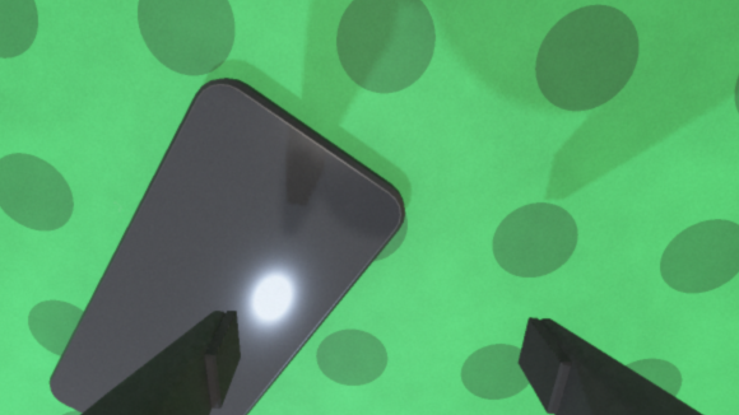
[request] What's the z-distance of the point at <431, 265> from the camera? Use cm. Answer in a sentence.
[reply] It's about 13.6 centimetres away.
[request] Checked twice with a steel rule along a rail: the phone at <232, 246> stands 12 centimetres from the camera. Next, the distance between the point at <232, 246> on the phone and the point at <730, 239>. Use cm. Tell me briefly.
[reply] Straight line: 16.6 centimetres.
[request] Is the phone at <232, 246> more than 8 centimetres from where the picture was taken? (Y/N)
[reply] Y
